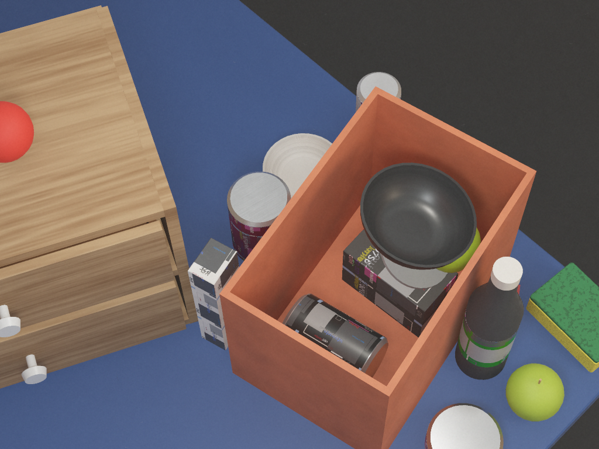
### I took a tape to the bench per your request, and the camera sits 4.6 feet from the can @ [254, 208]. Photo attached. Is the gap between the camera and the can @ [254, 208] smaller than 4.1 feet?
No.

